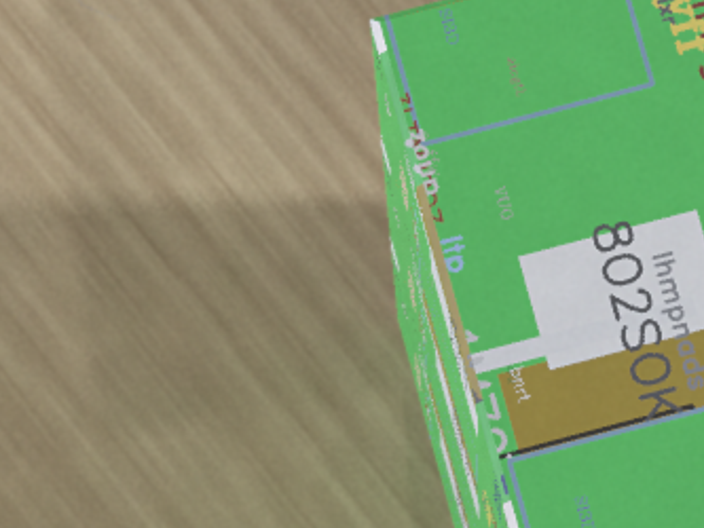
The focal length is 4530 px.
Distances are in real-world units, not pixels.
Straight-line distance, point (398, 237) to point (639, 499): 9.6 centimeters.
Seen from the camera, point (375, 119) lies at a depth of 63.5 centimeters.
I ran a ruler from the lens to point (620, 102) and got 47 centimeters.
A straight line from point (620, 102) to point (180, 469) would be 16.6 centimeters long.
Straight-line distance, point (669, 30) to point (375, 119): 16.3 centimeters.
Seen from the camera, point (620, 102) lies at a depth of 47 centimeters.
